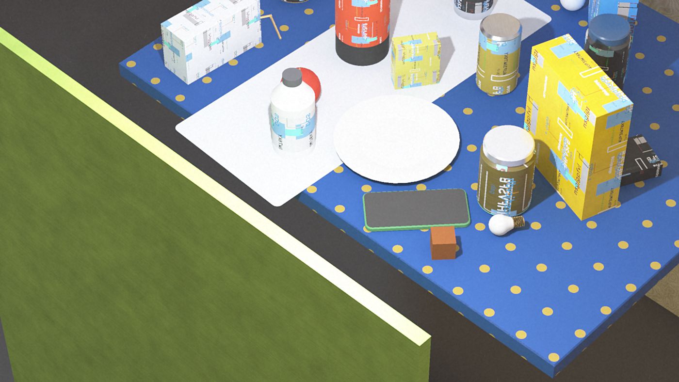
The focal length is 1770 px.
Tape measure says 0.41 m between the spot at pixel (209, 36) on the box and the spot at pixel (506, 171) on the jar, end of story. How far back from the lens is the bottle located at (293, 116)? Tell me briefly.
The depth is 1.95 m.
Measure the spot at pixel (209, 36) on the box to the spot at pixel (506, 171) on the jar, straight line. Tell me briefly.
Based on your figure, 0.41 m.
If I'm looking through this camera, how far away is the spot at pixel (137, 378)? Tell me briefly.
It's 2 m away.
